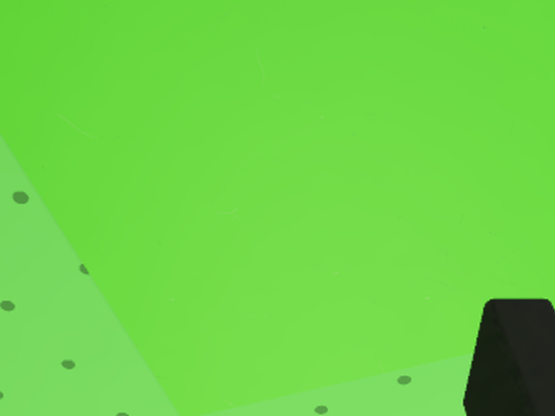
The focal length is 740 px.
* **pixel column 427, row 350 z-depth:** 38.8 cm
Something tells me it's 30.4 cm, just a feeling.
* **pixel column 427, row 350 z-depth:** 38.8 cm
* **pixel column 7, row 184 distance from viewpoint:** 31.9 cm
